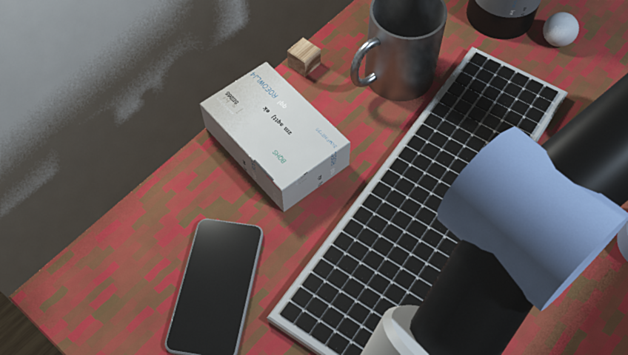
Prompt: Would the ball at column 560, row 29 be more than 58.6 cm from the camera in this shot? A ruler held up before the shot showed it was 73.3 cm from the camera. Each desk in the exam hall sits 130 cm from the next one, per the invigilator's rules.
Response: yep

